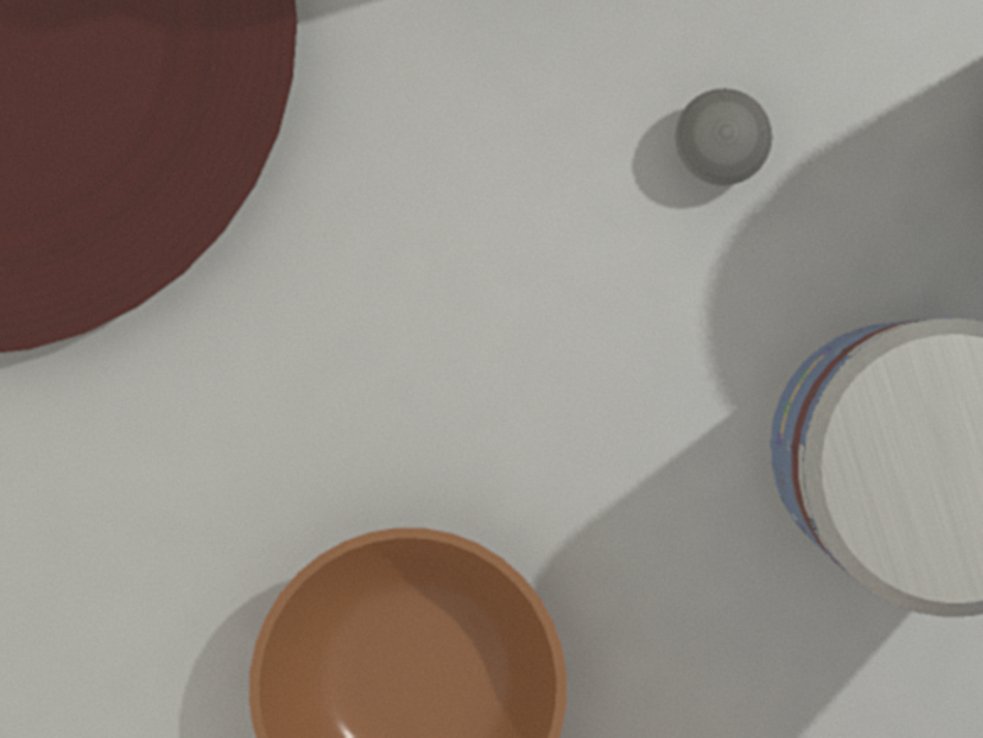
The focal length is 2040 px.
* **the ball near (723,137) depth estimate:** 59.2 cm.
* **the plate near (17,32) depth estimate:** 61.9 cm.
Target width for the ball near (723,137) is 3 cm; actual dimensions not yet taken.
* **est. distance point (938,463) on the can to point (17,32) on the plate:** 30.7 cm.
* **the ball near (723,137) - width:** 2.8 cm.
